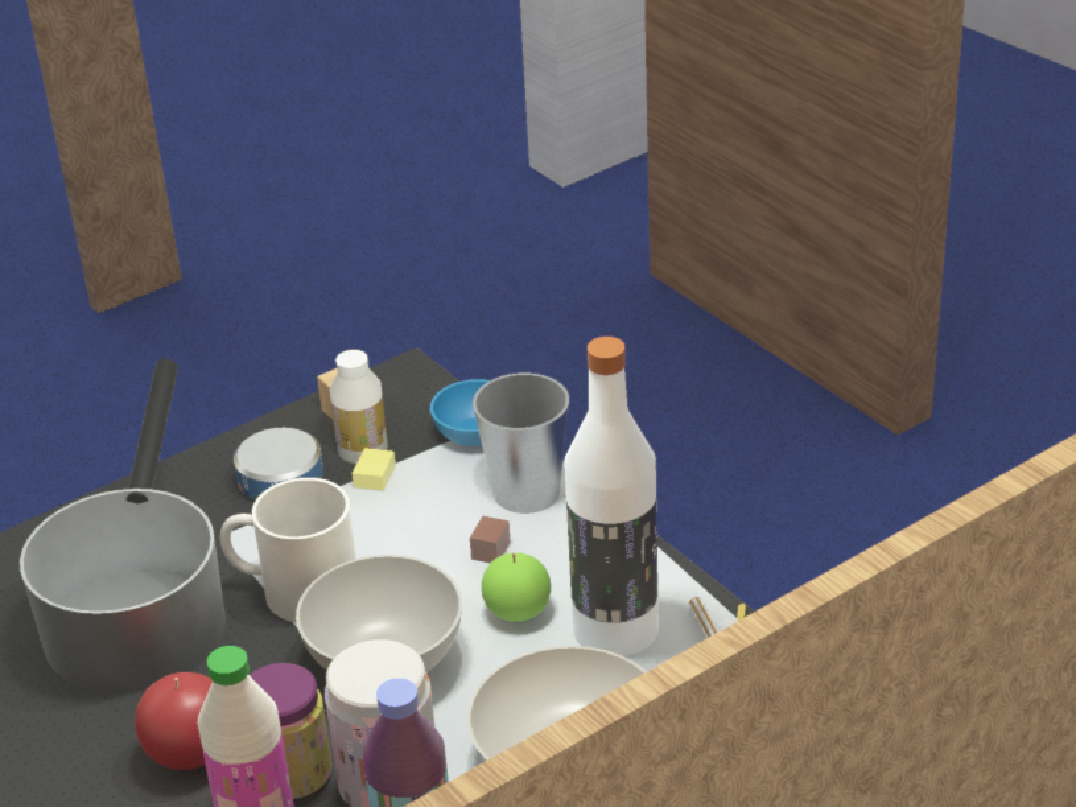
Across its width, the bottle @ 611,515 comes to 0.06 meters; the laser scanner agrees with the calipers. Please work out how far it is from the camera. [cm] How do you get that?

Physical size = 6.0 cm, as given
Edge pixels: (567, 497), (655, 495)
Size in pixels = √((655 − 567)² + (497 − 495)²) = 88 px
Focal length ≈ 2140 px
Distance from the camera = focal length × physical size ÷ size in pixels = 2140 × 6.0 ÷ 88 = 145.9 cm
